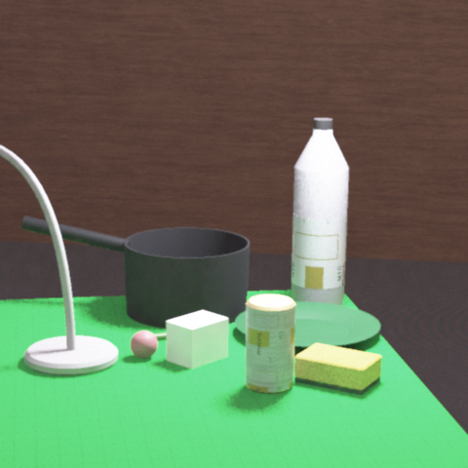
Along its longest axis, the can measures 0.13 meters.
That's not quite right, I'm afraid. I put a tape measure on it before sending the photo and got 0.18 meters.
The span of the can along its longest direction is 0.18 meters.
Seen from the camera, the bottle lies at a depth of 2.73 meters.
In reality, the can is 0.09 meters wide.
